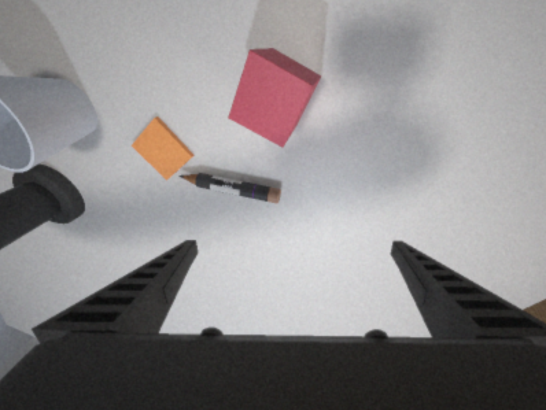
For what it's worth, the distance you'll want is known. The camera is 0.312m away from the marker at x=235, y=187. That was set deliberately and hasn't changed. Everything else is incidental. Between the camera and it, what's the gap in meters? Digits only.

0.312

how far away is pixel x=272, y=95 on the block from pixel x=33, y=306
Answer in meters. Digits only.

0.929

